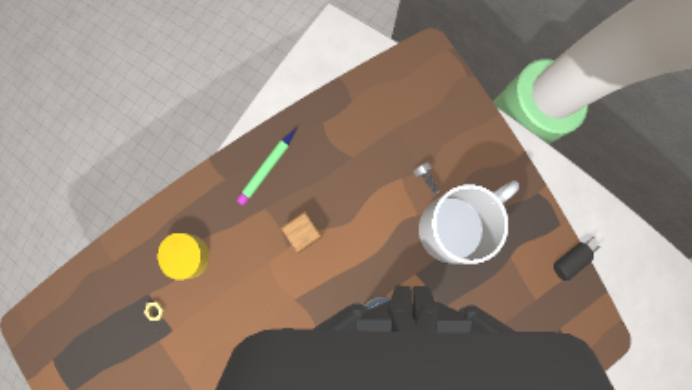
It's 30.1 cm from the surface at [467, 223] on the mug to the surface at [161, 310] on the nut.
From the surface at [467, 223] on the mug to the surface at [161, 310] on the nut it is 30.1 cm.
